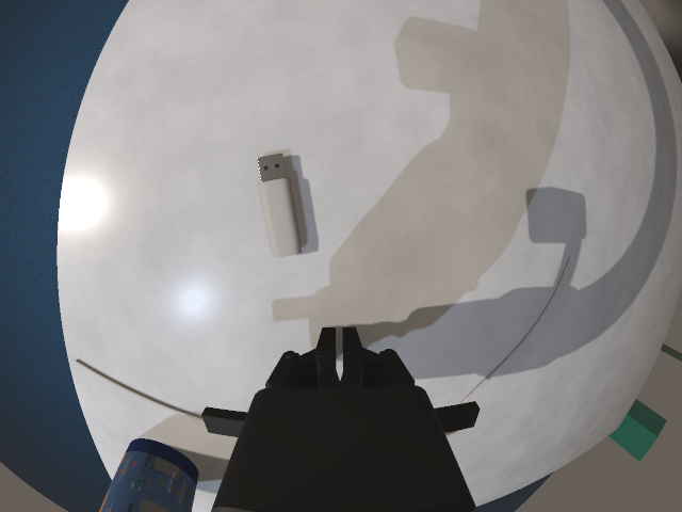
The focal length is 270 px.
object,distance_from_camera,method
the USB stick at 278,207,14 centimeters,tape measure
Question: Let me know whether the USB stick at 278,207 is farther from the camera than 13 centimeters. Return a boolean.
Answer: true

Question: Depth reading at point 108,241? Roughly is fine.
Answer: 13 centimeters

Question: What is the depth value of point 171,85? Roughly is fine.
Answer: 12 centimeters

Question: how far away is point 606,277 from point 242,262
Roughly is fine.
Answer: 41 centimeters

